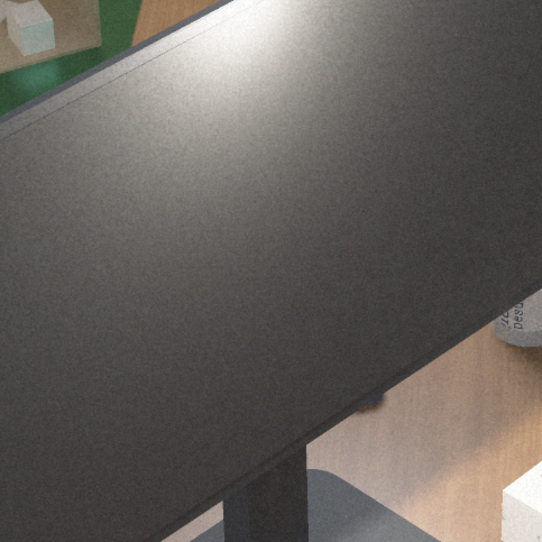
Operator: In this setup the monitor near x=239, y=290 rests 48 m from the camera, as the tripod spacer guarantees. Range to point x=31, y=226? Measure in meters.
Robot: Looks like 1.58 m.
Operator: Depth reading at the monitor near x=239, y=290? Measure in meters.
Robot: I think there's been a mix-up: it looks like 1.75 m, not 48 m.
